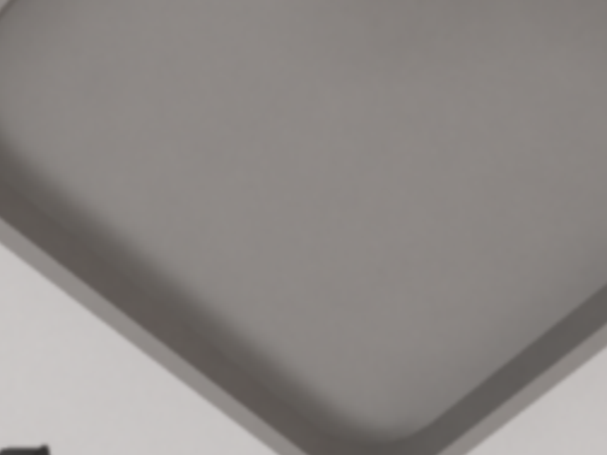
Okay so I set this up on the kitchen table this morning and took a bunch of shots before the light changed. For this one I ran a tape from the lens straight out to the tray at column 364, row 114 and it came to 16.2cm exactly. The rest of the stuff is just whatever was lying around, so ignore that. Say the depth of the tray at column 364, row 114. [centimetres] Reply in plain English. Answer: You said it's 16.2 centimetres.
